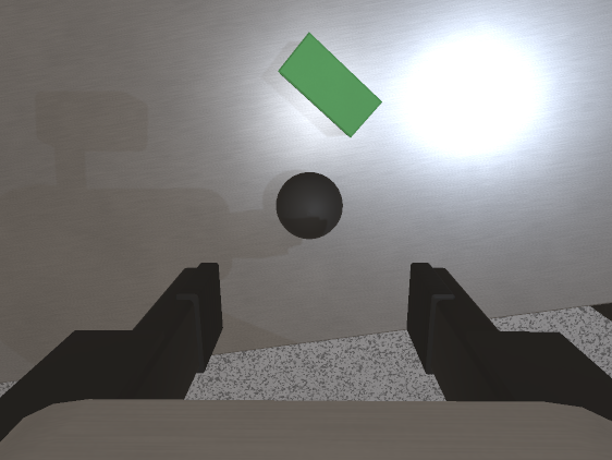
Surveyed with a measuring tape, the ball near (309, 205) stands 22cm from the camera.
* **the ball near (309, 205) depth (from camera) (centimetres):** 22
